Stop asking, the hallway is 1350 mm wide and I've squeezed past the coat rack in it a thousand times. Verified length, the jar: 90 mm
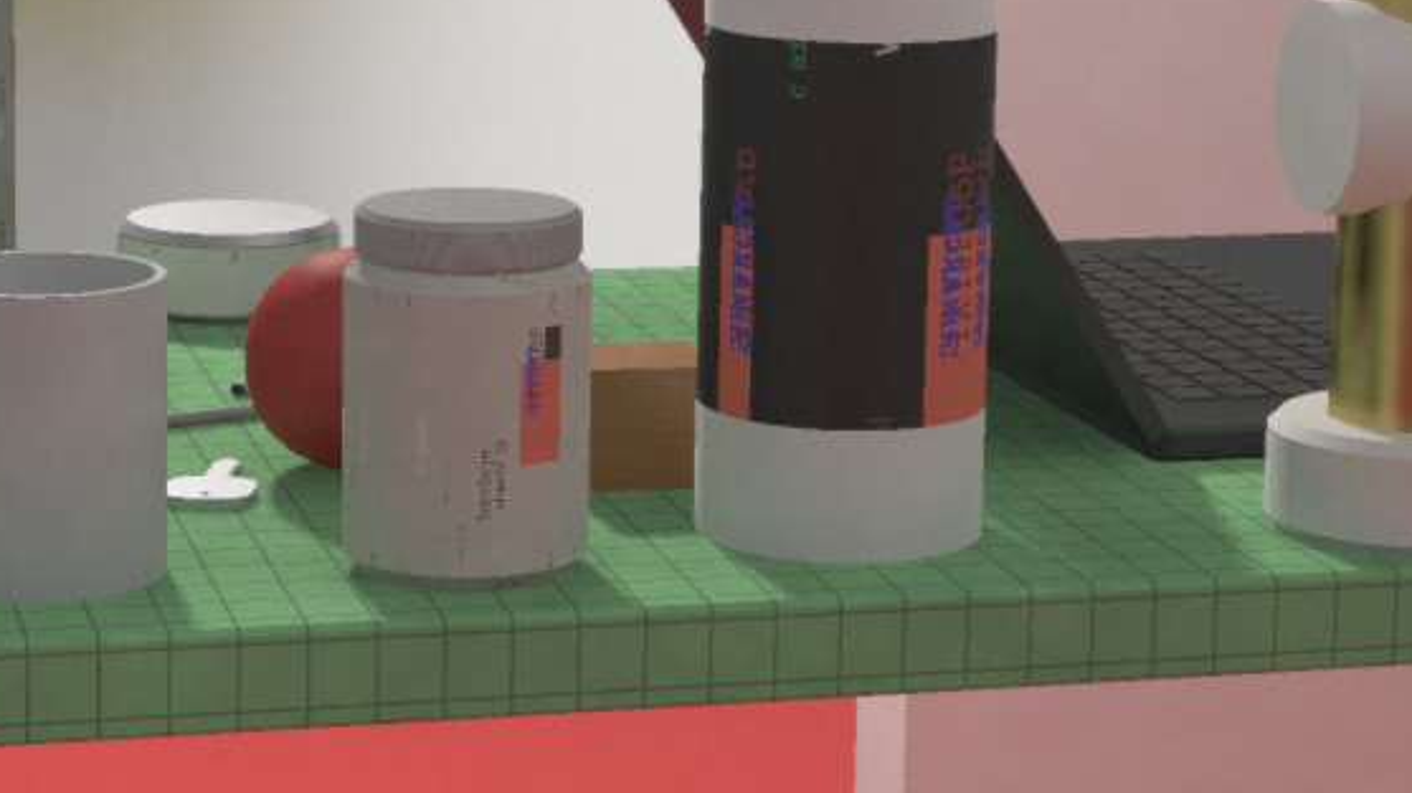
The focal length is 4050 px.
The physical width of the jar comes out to 54 mm.
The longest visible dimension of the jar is 90 mm.
